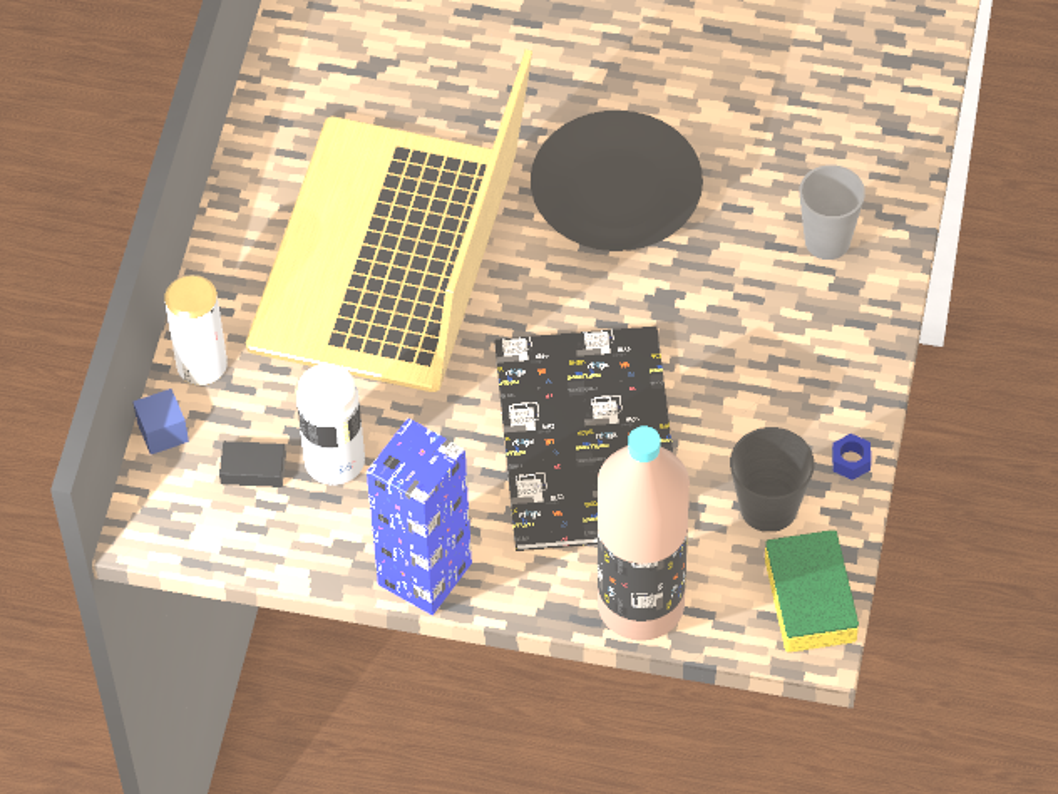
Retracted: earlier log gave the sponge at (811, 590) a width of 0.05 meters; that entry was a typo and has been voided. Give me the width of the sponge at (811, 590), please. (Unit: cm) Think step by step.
Distance ≈ 379.7 cm
Endpoints: (773, 599), (847, 582)
Size in the image = √((847 - 773)² + (599 - 582)²) = 76 px
Focal length ≈ 3810 px
Real size = distance · size in the image / focal length = 379.7 · 76 / 3810 = 7.6 cm
